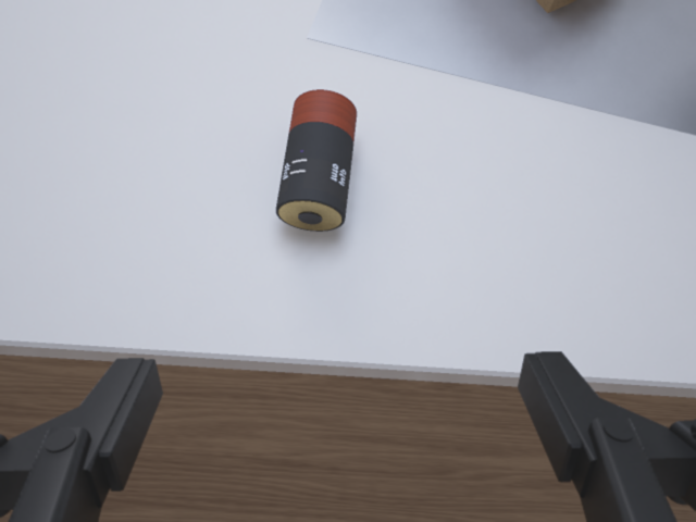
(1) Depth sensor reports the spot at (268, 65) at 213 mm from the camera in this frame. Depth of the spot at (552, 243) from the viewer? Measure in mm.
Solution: ~188 mm
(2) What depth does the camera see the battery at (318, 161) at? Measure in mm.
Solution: ~170 mm
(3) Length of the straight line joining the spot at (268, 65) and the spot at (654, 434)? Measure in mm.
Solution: ~194 mm
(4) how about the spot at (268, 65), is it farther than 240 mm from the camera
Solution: No
